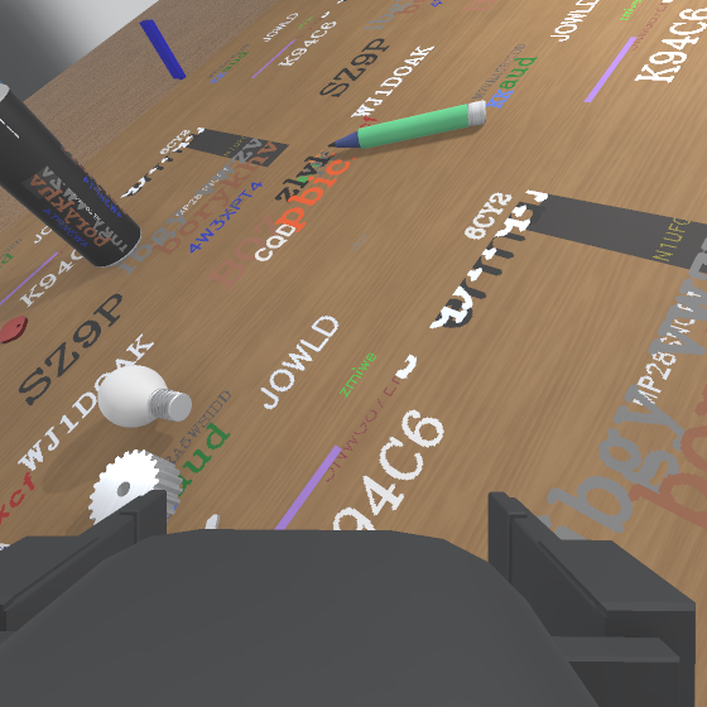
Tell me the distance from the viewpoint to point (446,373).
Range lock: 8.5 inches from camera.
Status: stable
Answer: 8.5 inches.
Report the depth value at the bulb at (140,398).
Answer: Approx. 9.1 inches.
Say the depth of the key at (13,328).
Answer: Approx. 14 inches.
